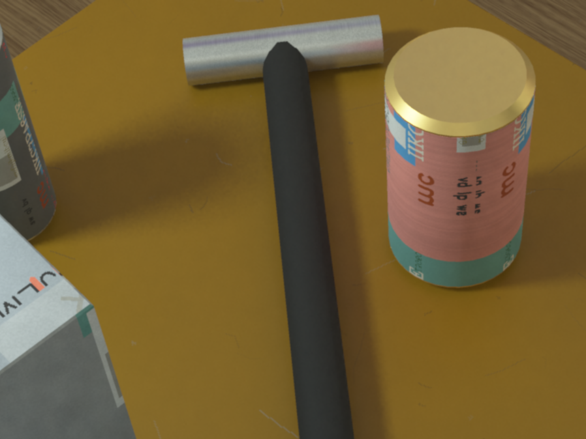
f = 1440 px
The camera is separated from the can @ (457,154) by 63 cm.
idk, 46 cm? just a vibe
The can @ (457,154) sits 63 cm from the camera.
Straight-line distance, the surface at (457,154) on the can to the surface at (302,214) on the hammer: 11 cm.
